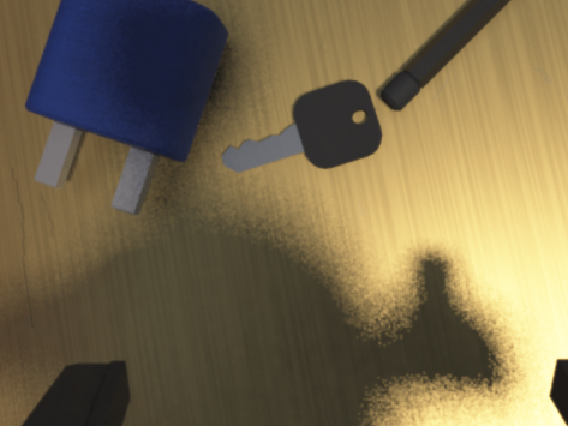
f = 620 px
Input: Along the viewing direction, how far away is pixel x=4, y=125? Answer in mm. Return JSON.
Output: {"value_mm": 174}
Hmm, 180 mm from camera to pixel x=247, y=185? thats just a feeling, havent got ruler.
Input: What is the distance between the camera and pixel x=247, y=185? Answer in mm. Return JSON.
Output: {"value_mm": 164}
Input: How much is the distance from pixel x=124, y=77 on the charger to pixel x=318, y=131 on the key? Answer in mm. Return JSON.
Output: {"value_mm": 50}
